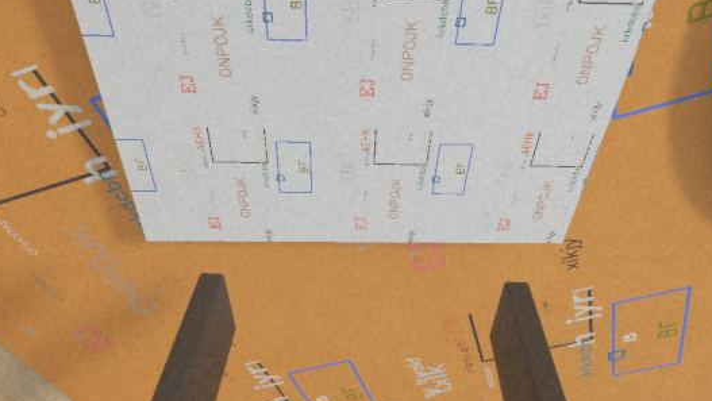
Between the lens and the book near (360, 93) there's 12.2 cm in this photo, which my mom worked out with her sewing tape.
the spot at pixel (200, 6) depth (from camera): 10.9 cm.
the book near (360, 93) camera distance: 12.2 cm.
